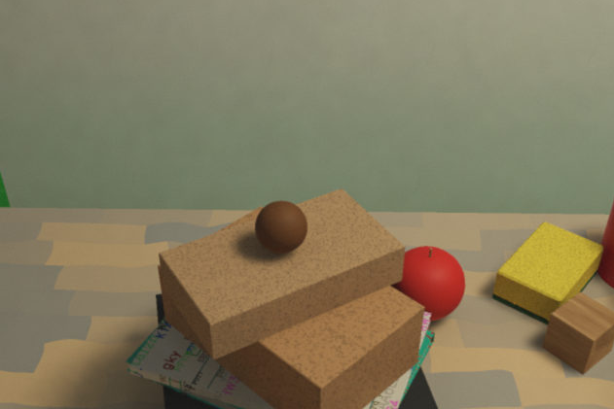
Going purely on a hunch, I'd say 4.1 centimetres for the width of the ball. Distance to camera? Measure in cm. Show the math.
True size ≈ 3.8 cm
Endpoints: (255, 227), (307, 227)
Size in the image = 307 - 255 = 52 px
Focal length ≈ 810 px
Depth = focal length × true size / size in the image = 810 × 3.8 / 52 = 59.2 cm
